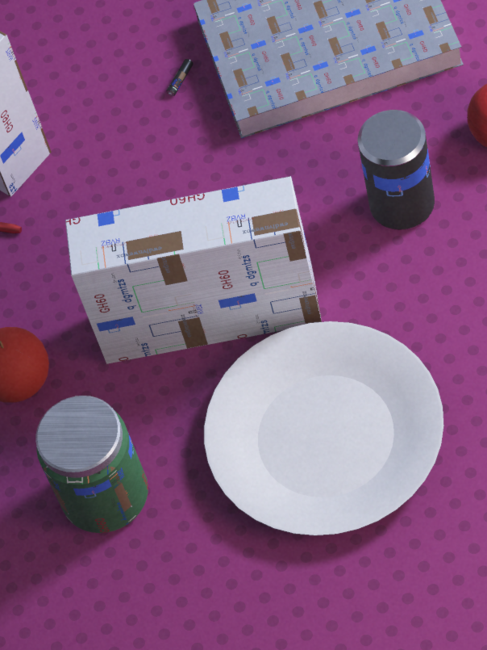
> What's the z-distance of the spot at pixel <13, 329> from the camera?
~2.25 metres.
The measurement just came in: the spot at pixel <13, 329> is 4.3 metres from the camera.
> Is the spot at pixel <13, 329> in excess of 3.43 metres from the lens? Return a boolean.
True
